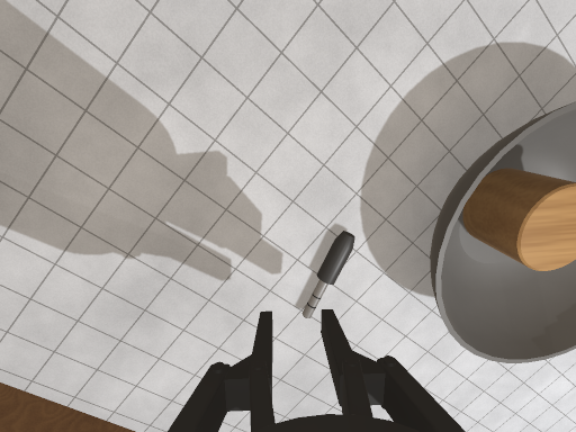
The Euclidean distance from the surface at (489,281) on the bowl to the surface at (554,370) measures 0.145 metres.
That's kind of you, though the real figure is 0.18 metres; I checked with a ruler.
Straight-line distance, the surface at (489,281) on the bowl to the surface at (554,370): 0.18 metres.
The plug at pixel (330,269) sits 0.228 metres from the camera.
